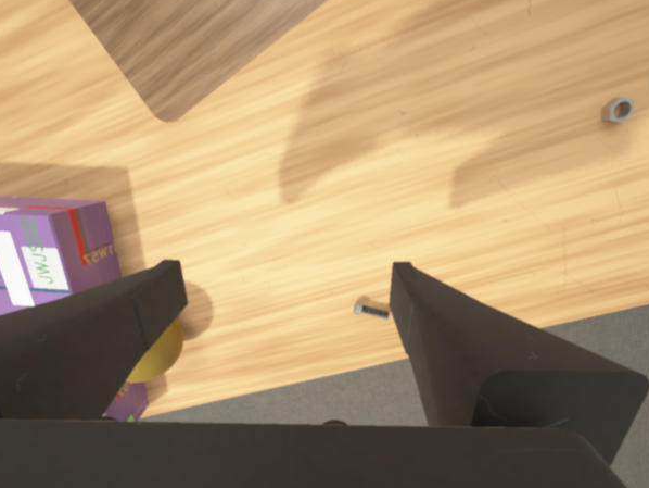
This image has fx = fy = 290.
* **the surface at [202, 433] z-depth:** 1.5 in.
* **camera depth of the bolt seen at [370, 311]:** 6.6 in.
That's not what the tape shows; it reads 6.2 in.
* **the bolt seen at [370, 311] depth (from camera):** 6.2 in.
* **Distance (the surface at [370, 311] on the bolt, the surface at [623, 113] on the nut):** 5.5 in.
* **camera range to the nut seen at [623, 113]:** 4.9 in.
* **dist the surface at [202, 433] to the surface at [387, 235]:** 4.9 in.
